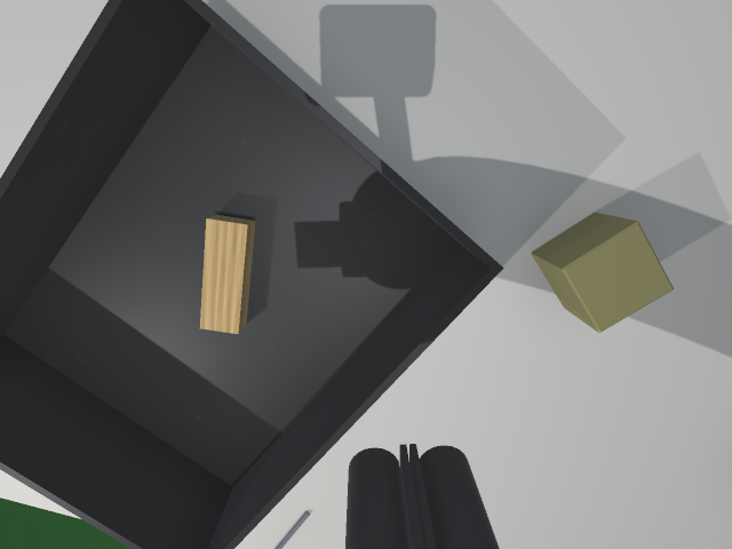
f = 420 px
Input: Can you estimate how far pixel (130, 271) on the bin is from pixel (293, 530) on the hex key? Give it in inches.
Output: About 9.4 inches apart.
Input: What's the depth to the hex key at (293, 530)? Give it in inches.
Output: Roughly 13.2 inches from the viewpoint.
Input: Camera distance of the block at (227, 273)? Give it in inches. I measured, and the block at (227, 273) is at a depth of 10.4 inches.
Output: The depth is 10.4 inches.
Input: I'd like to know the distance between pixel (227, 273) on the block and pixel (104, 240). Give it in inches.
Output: Straight line: 3.6 inches.
